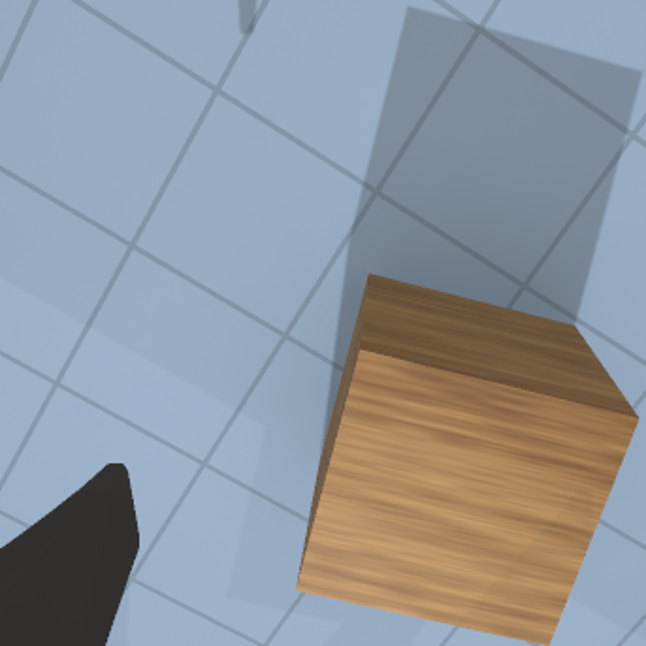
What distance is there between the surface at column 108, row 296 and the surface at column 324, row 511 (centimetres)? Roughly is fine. It's about 9cm.
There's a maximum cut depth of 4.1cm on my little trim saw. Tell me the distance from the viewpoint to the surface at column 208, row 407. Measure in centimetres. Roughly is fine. Roughly 21cm from the viewpoint.
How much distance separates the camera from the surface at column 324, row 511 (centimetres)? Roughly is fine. 15cm or so.
